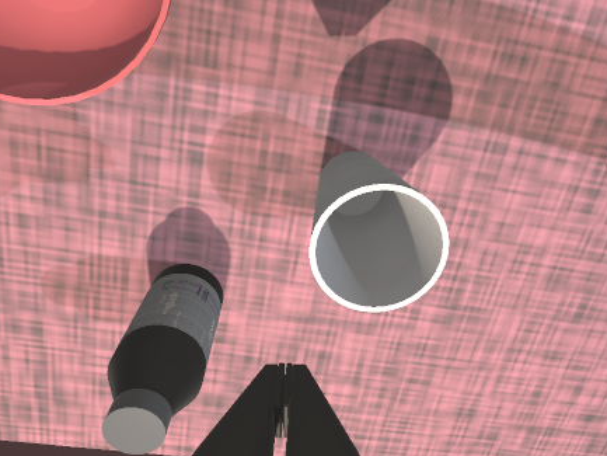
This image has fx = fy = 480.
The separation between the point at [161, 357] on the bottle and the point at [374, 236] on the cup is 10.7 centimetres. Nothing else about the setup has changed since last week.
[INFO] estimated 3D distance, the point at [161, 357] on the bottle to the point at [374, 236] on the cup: 10.7 centimetres
